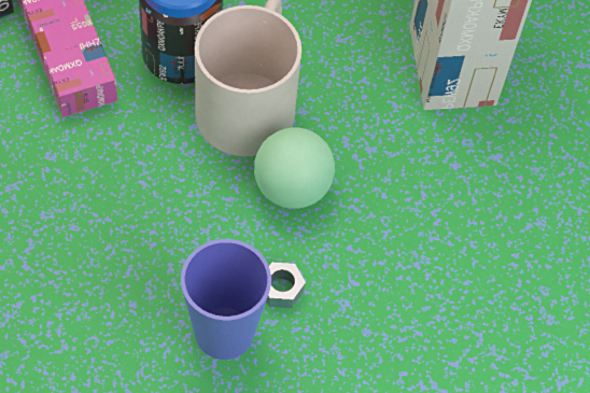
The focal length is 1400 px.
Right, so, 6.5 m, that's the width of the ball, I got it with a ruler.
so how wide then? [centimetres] About 6.5cm, going by the photo. Is 6.5 m a typo?
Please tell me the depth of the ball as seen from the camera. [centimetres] 113cm
